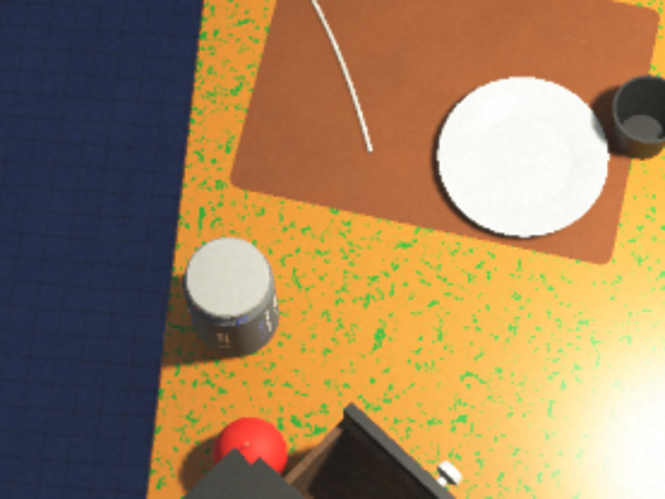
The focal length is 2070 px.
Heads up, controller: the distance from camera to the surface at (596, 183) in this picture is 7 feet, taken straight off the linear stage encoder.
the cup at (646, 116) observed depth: 7 feet
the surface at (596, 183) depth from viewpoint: 7 feet
